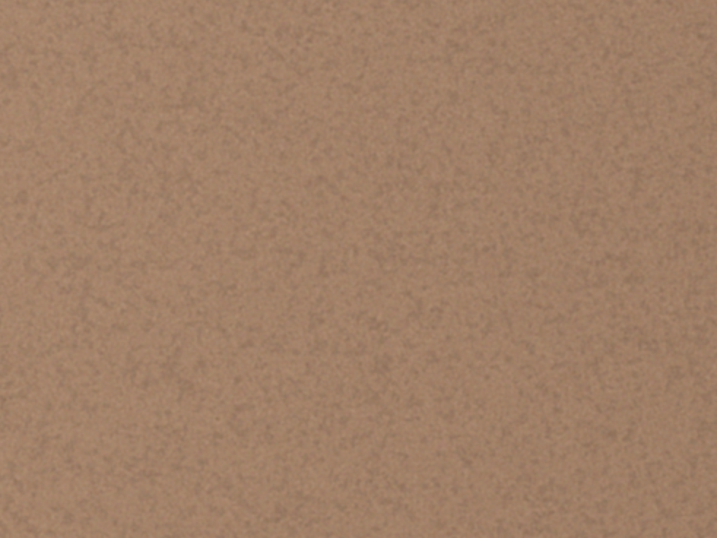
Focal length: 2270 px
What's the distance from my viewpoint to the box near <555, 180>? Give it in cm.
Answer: 31.4 centimeters
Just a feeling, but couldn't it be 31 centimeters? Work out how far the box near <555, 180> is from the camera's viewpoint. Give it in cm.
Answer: 31.4 centimeters
